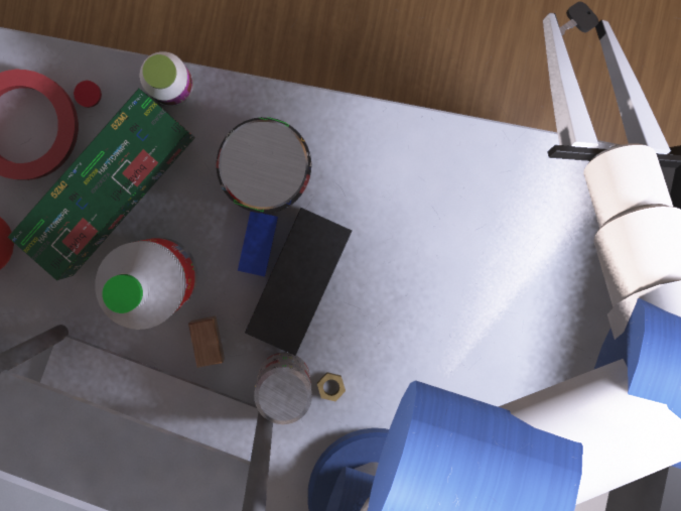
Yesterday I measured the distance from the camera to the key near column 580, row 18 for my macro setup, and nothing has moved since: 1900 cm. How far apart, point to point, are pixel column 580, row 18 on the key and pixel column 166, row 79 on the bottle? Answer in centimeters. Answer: It's about 37 cm.
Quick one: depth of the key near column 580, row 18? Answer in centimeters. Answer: It looks closer to 106 cm, so I'd double-check that 1900 cm.
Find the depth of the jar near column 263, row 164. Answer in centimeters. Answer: Roughly 117 cm.
